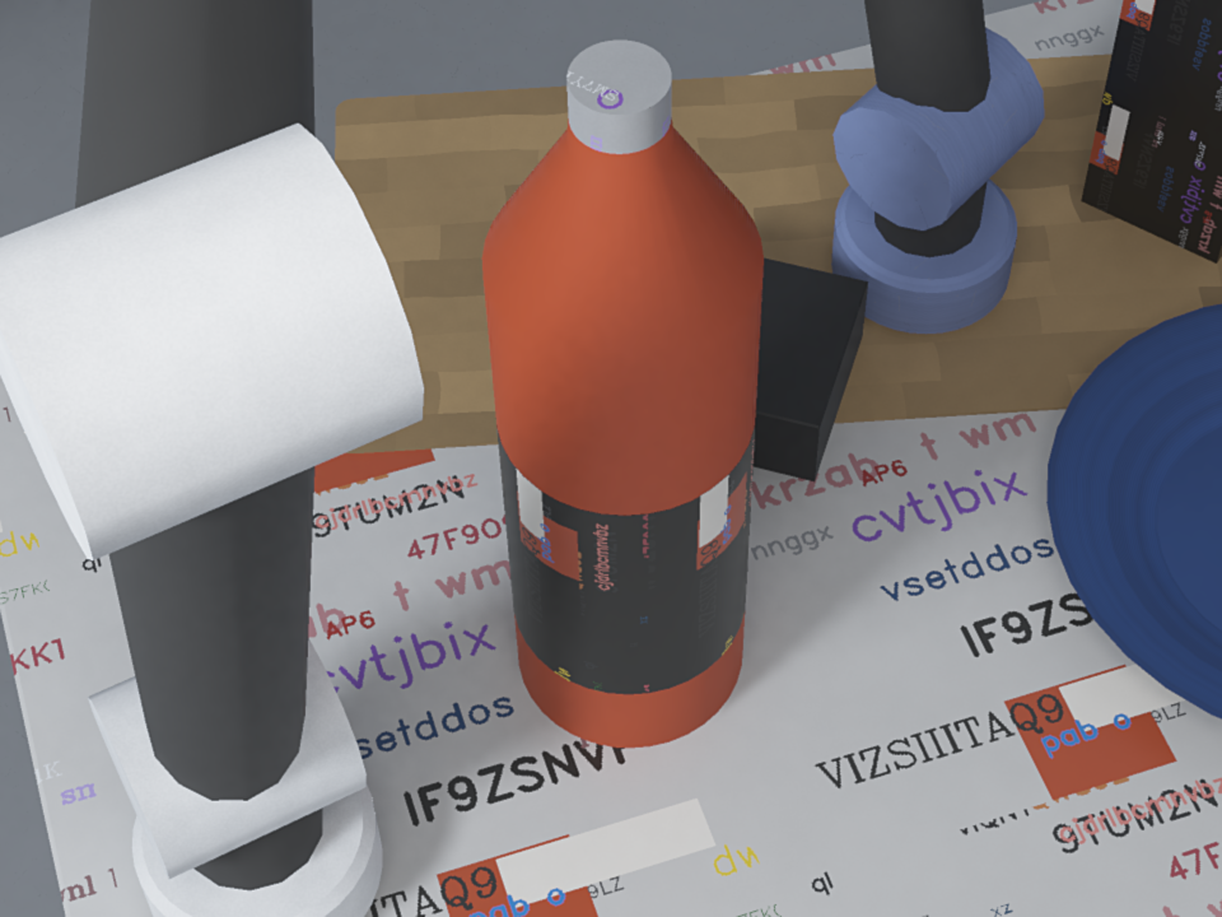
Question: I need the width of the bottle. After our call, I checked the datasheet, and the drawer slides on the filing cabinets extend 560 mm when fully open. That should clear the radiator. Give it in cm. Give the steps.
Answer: Depth ≈ 77.3 cm
Edges: (494, 394), (755, 394)
Apparent size = 755 - 494 = 261 px
Focal length ≈ 2390 px
Actual size = depth × apparent size / focal length = 77.3 × 261 / 2390 = 8.4 cm
